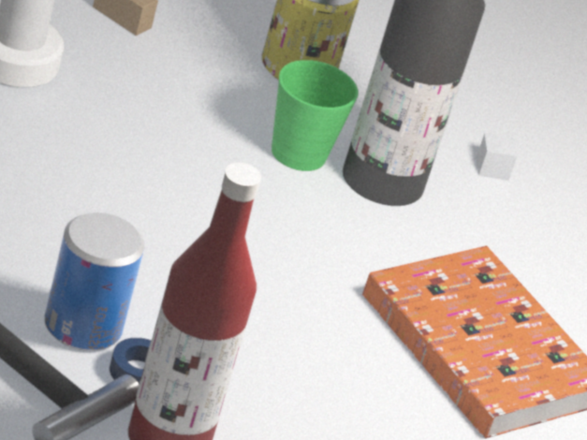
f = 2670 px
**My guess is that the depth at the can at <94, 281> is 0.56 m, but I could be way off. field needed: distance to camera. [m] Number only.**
2.4

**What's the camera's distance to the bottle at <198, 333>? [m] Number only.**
2.26

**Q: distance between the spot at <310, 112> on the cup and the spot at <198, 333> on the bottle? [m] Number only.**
0.48

